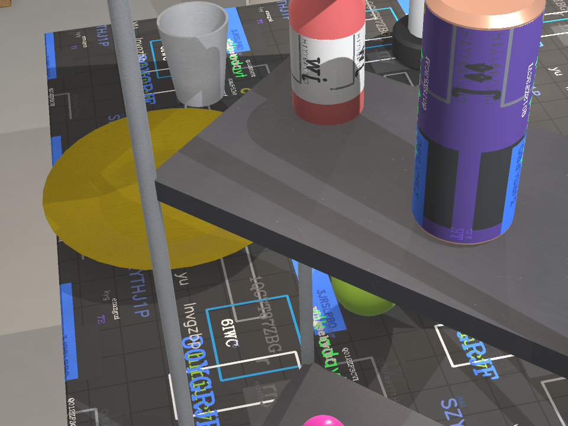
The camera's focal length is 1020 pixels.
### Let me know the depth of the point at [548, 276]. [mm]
The camera is 503 mm from the point at [548, 276].

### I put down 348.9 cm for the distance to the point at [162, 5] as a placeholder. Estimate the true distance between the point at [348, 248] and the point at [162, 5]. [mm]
Roughly 2795 mm in a straight line.

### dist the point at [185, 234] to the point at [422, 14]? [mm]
That's roughly 406 mm.

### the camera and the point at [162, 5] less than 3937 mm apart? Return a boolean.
true

